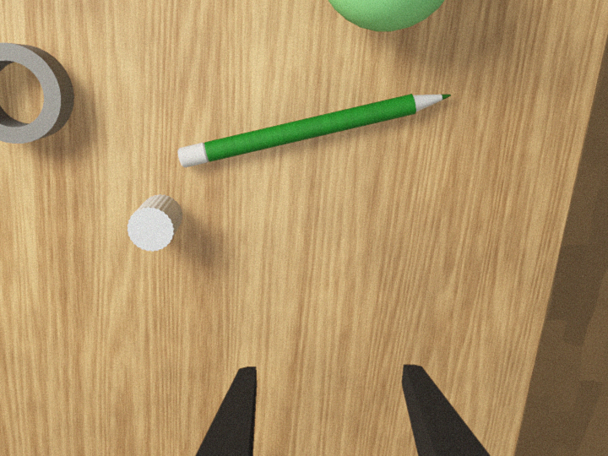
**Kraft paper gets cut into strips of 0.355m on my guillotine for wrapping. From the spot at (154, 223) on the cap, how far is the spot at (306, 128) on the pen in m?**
Between the spot at (154, 223) on the cap and the spot at (306, 128) on the pen, the distance is 0.093m.

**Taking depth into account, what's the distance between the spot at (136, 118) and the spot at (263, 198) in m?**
Measured in 3D, the distance from the spot at (136, 118) to the spot at (263, 198) is 0.081m.

